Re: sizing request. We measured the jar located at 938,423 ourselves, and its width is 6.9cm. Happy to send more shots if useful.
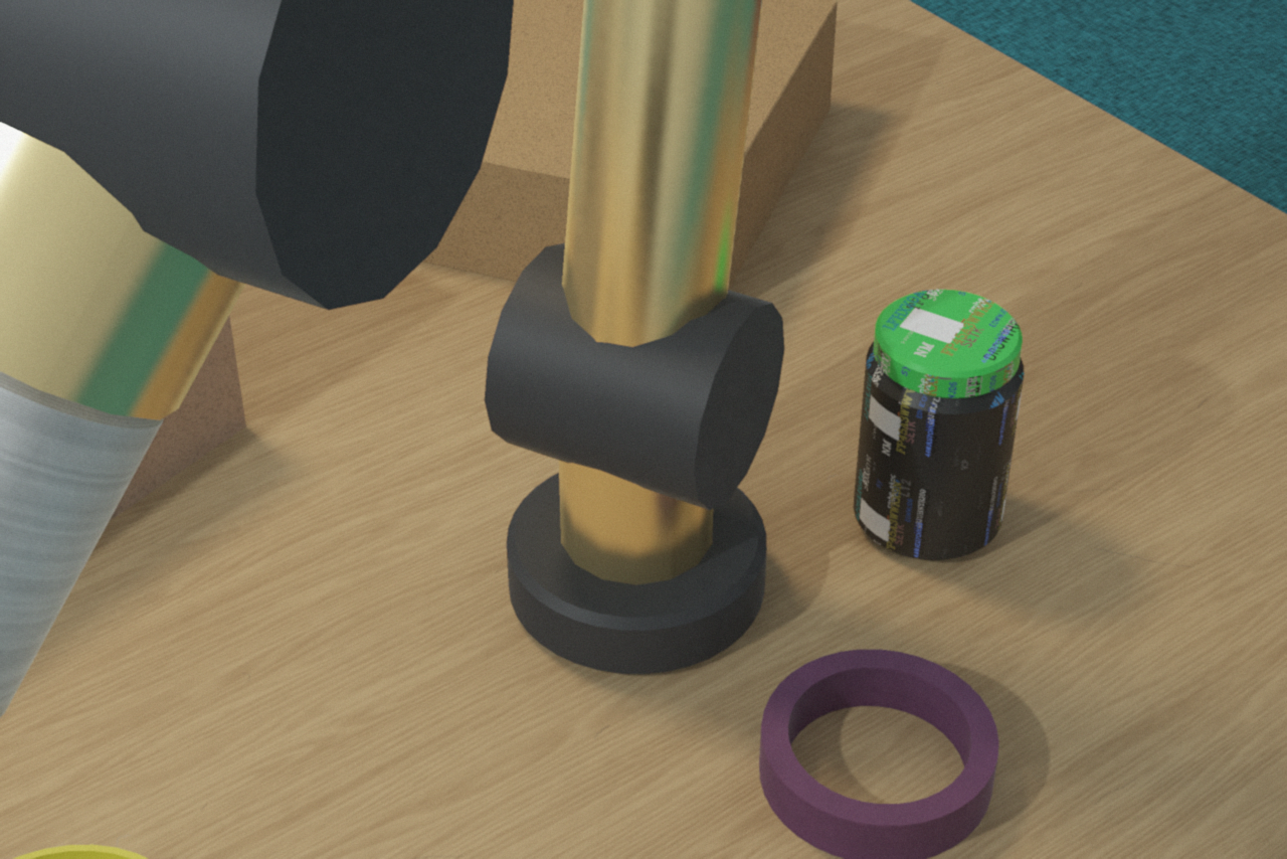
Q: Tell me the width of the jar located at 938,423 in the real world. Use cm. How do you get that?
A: Physical size ~ 6.9 cm (your figure)
Answer: 6.9 cm
